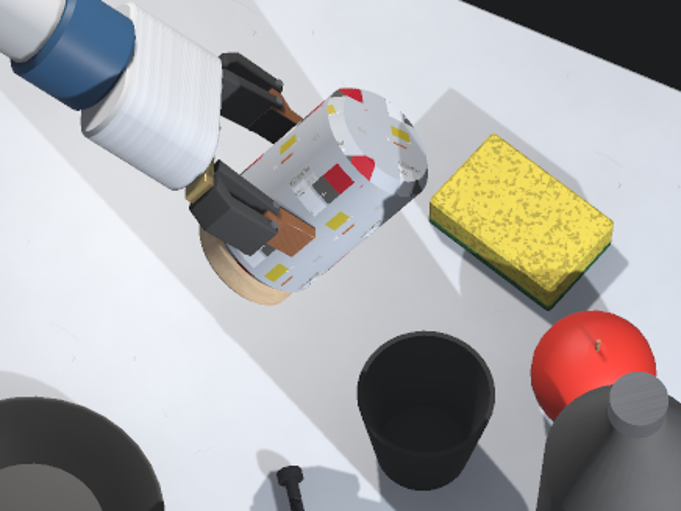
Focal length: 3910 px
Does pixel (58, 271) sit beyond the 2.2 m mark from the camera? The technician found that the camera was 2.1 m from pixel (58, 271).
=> No
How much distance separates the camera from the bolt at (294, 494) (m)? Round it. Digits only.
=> 2
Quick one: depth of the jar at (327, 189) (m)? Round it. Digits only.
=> 1.9
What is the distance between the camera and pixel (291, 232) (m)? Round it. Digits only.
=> 1.9
